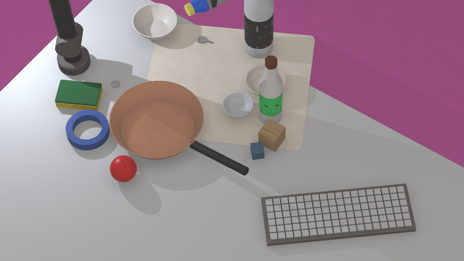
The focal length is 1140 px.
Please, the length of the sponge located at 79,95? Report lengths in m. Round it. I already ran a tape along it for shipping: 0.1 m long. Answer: 0.1
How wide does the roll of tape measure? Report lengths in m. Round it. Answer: 0.1
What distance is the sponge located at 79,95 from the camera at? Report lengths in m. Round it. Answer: 2.5
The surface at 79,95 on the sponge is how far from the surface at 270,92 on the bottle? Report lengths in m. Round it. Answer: 0.4
